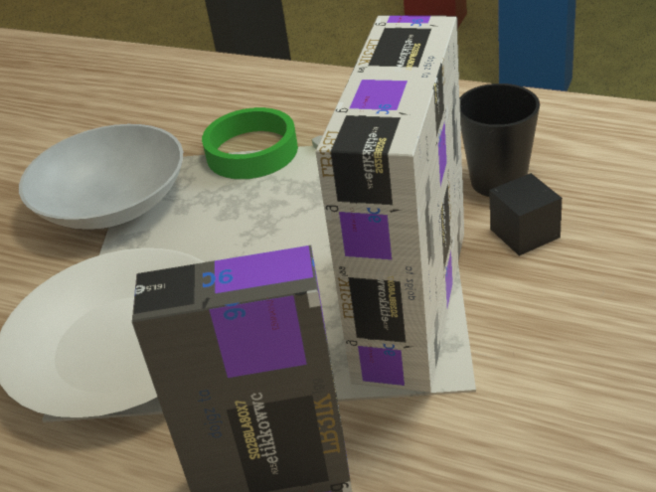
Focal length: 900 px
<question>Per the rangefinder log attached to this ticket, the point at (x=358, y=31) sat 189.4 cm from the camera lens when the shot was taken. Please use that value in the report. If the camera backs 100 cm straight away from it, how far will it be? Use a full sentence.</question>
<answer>Going by the figure you gave, it's 289.4 cm.</answer>
